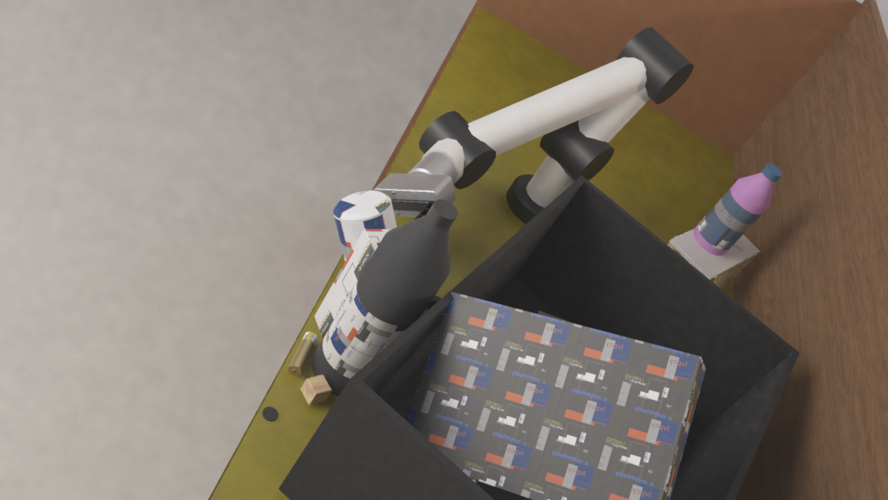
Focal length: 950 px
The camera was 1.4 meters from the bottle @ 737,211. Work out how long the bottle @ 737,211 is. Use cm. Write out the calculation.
Distance = 140.0 cm (as stated)
Edges: (703, 248), (776, 167)
Size in the image = √((776 − 703)² + (248 − 167)²) = 109 px
Actual size = distance × size in the image ÷ focal length = 140.0 × 109 ÷ 950 = 16.1 cm
